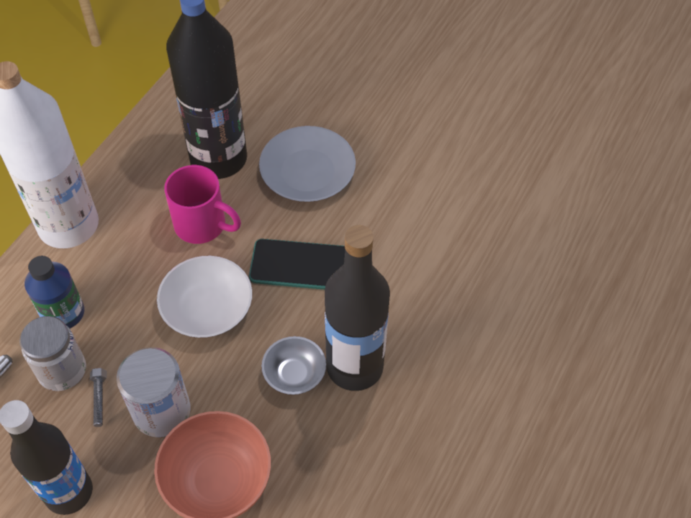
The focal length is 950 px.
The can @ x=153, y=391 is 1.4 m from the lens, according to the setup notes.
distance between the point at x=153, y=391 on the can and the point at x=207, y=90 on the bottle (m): 0.515
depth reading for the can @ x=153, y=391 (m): 1.4
